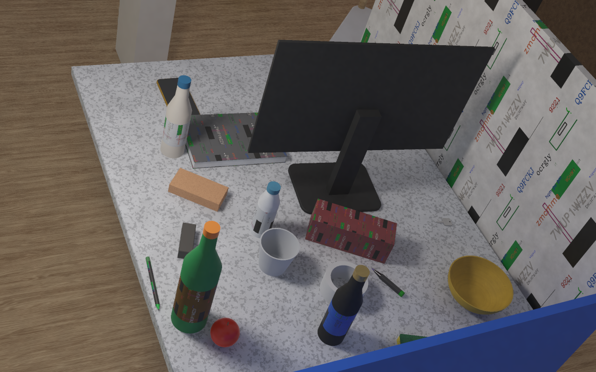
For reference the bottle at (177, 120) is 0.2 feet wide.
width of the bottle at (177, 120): 0.2 feet.
